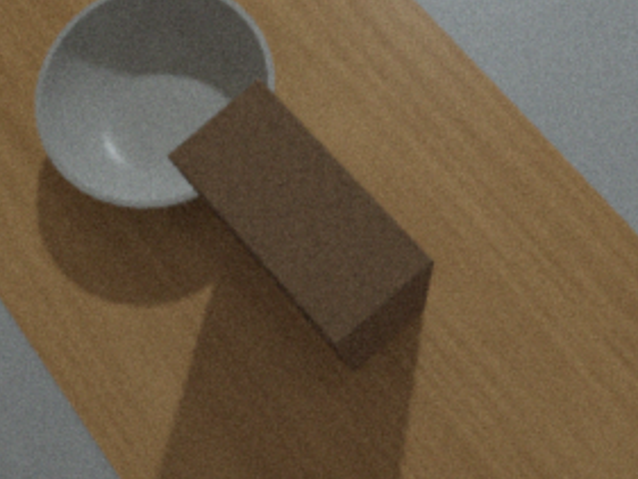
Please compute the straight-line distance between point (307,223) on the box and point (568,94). Estimated: 0.174 m.
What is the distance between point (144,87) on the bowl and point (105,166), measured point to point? Straight line: 0.047 m.
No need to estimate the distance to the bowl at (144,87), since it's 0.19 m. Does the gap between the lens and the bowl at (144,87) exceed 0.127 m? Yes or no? Yes
